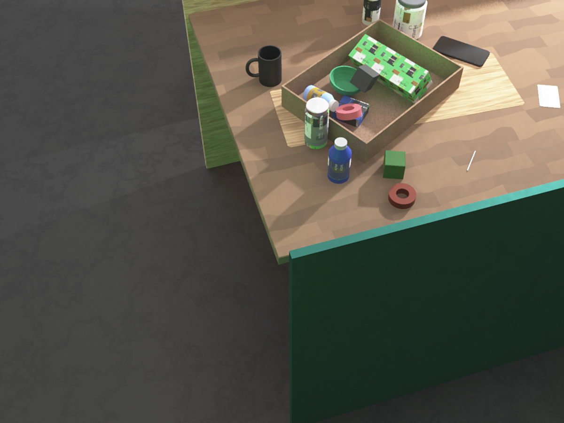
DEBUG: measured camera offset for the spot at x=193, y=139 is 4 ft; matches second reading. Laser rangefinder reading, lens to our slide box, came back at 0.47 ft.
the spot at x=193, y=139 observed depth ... 4 ft.
